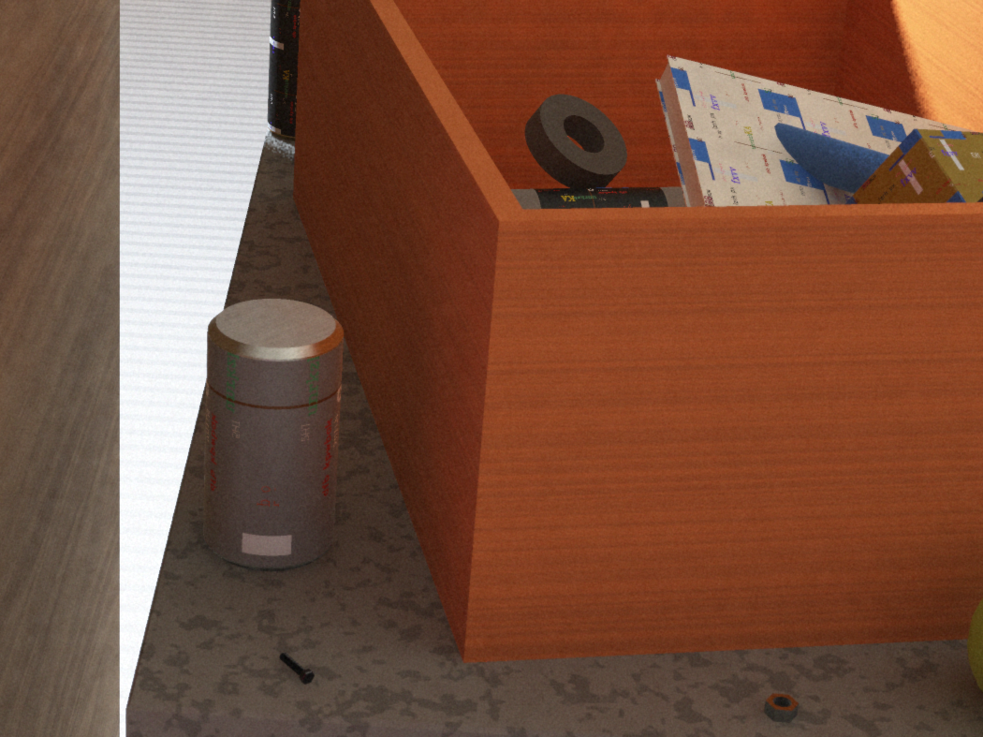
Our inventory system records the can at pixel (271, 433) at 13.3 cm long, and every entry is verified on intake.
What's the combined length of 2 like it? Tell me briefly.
That would be 26.6 cm.
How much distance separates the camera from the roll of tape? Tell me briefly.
139.7 cm.
